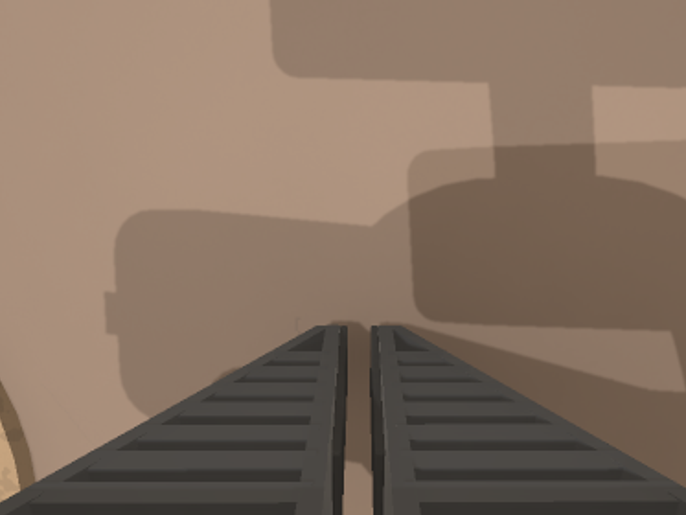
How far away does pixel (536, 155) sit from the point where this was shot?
About 3.3 in.

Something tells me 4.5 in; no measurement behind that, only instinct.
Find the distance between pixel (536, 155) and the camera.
About 3.3 in.

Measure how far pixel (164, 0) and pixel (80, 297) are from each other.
About 2.4 in.

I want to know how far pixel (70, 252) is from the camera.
About 4.4 in.

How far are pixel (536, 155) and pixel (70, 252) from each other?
About 3.7 in.

